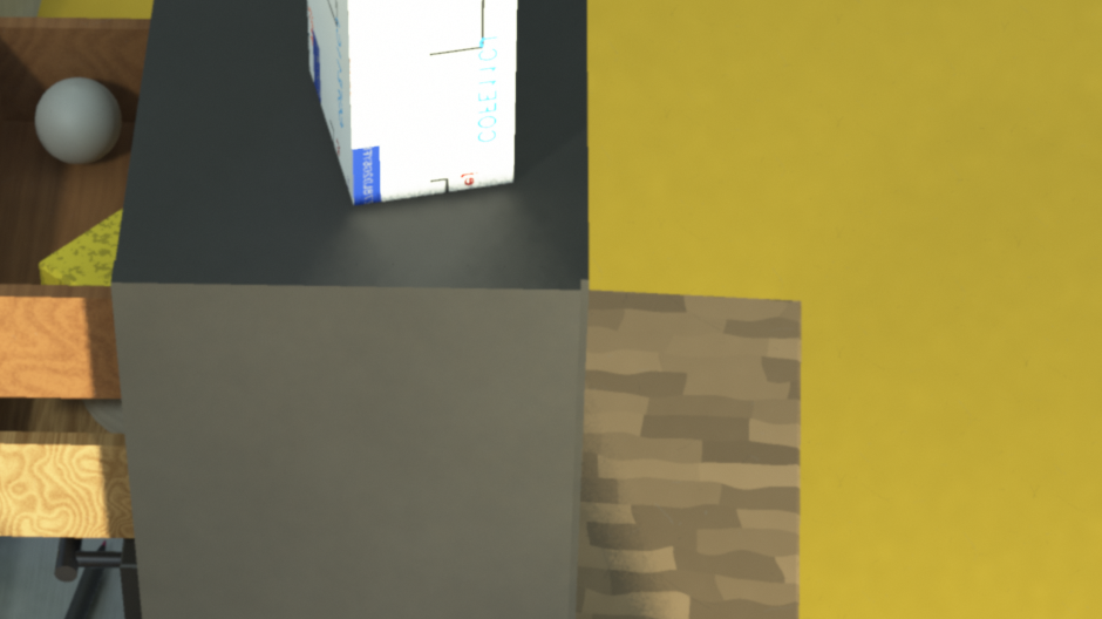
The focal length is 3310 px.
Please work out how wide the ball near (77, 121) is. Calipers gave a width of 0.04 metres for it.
0.04 metres

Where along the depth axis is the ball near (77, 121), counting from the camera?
That's 1.55 metres.

